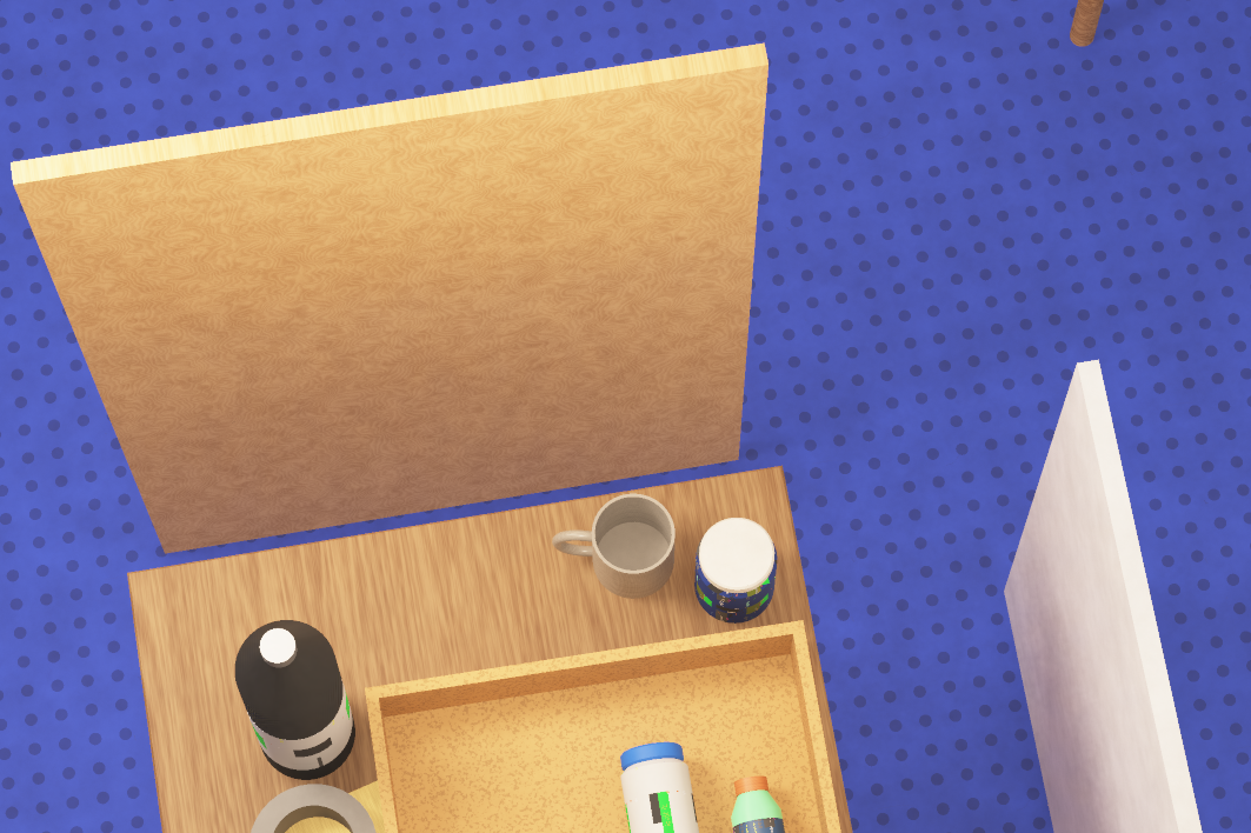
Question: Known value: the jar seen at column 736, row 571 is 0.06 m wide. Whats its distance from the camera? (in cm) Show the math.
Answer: Physical size ~ 6.0 cm (from the question)
Endpoints: (696, 568), (775, 572)
Size in the image = sqrt((775 - 696)**2 + (572 - 568)**2) = 79 px
Focal length ~ 3960 px
Distance = focal length * physical size / size in the image = 3960 * 6.0 / 79 = 300.8 cm
